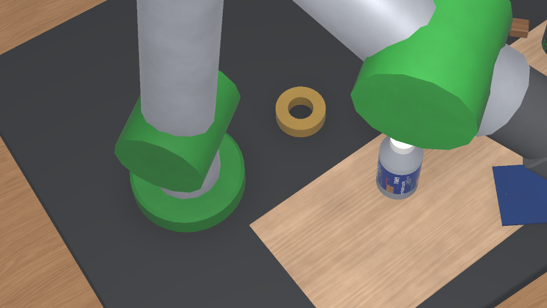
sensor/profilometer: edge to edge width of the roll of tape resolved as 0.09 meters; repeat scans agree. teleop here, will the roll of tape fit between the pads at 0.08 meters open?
no
